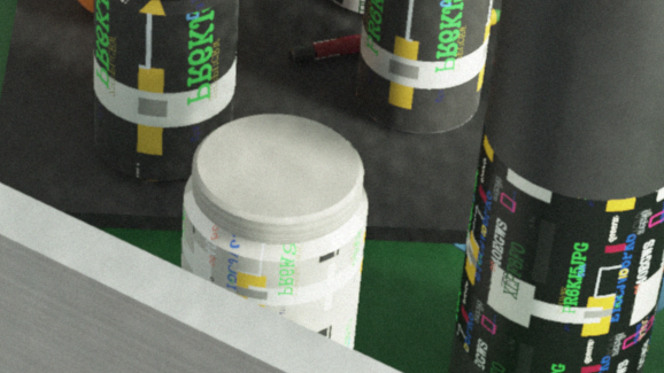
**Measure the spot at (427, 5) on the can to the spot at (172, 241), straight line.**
Just about 17.4 cm.

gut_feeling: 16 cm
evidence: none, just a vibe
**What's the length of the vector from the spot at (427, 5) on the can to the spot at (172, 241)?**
Roughly 17.4 cm.

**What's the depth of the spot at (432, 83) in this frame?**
Depth: 112.4 cm.

